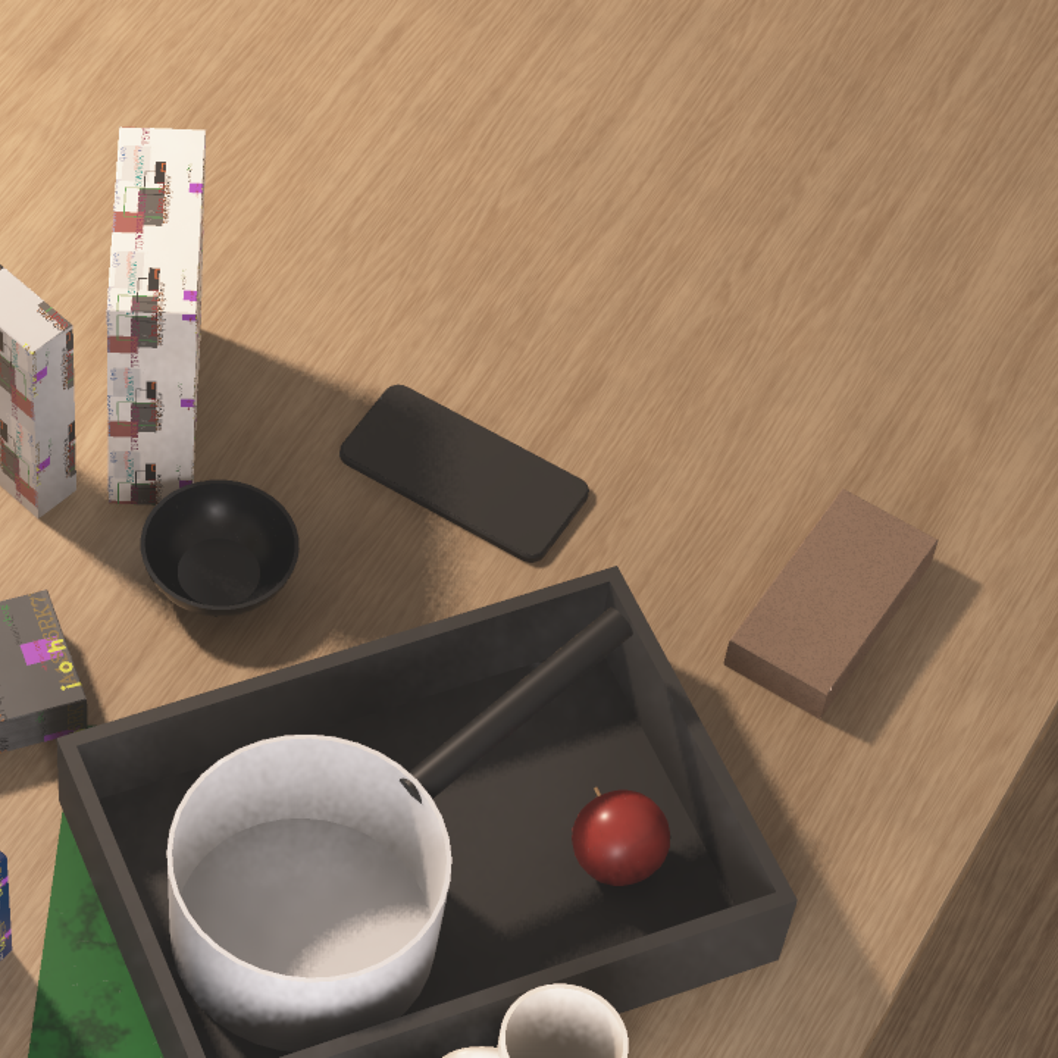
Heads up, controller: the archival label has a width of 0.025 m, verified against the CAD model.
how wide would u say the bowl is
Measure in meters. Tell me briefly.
I'd estimate 0.1 m.
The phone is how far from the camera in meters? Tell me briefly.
Maybe 2.35 m.
